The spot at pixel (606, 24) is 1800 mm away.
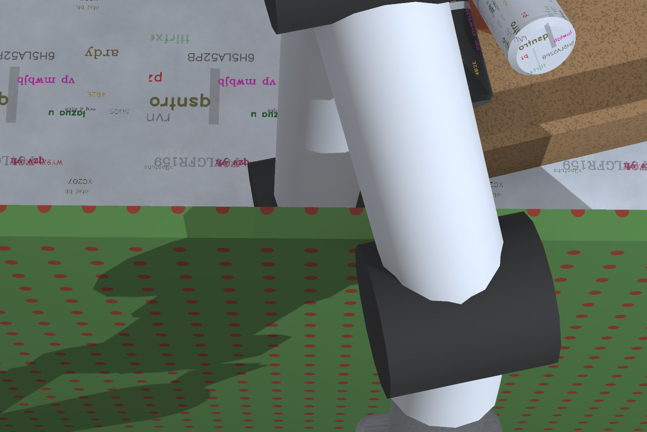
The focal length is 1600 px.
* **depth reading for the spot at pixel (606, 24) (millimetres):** 1800
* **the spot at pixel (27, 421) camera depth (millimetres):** 1597
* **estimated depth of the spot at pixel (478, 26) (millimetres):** 1788
